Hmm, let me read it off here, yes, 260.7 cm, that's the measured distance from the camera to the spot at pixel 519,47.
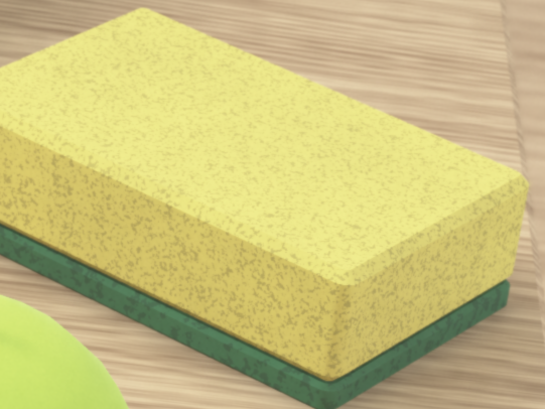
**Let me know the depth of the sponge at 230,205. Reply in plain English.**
67 cm from the camera.

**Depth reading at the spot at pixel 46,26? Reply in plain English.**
The camera is 79.6 cm from the spot at pixel 46,26.

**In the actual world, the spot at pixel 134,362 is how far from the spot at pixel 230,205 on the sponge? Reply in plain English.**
3.4 cm

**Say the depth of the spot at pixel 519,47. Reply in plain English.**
No need to estimate: it's 260.7 cm.

